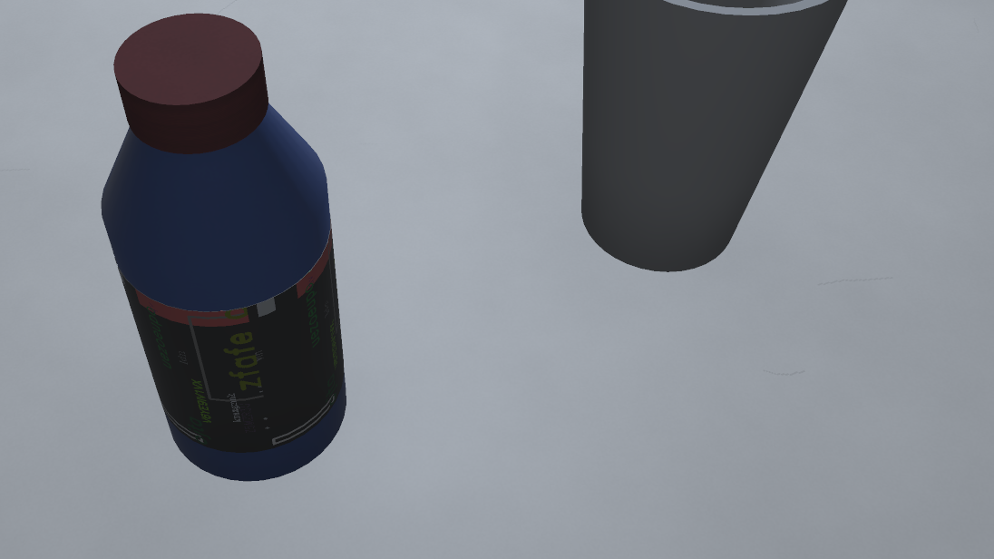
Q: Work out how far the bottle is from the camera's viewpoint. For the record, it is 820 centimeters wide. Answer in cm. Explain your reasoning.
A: 820 centimeters can't be right, so I'll go by the picture.
Physical span ≈ 4.9 cm
Endpoints: (121, 278), (329, 214)
Apparent span = √((329 − 121)² + (278 − 214)²) = 218 px
Focal length ≈ 1080 px
Depth = focal length × physical span ÷ apparent span = 1080 × 4.9 ÷ 218 = 24.3 cm
